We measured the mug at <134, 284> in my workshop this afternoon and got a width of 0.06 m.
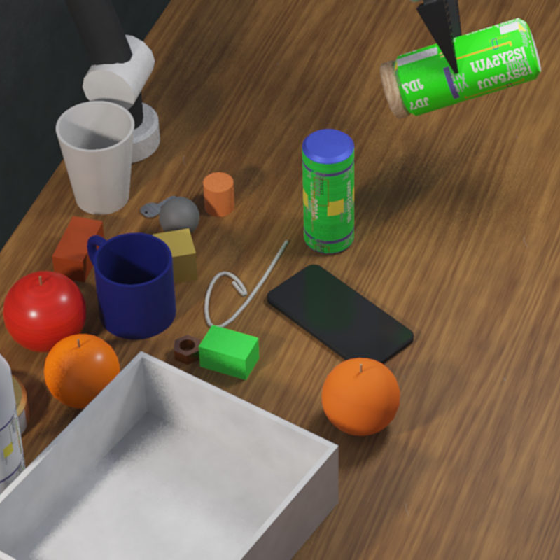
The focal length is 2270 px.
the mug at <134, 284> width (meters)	0.06
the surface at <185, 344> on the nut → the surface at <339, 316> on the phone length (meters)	0.12
